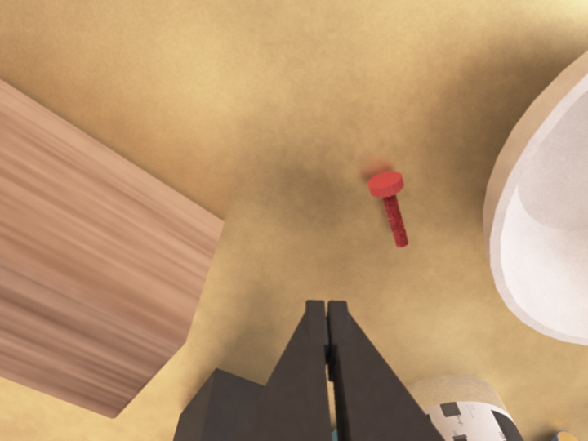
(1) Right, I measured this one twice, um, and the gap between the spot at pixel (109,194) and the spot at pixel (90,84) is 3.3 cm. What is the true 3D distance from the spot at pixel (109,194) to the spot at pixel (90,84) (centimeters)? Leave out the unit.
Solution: 3.3
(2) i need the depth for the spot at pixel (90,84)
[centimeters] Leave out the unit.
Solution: 9.7
